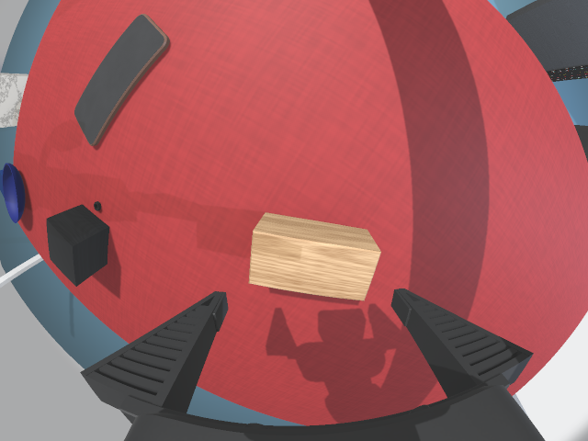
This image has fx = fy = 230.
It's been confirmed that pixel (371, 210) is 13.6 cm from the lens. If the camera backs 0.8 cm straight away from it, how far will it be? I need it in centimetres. 14.4 cm
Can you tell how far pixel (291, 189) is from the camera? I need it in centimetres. 13.6 cm
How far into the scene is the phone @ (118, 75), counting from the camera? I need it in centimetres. 11 cm
